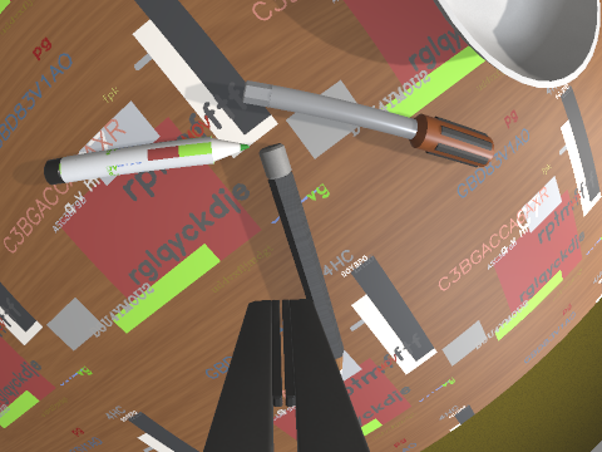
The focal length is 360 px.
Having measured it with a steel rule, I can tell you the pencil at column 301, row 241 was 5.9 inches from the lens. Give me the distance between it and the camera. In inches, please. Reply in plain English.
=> It's 5.9 inches, as stated.
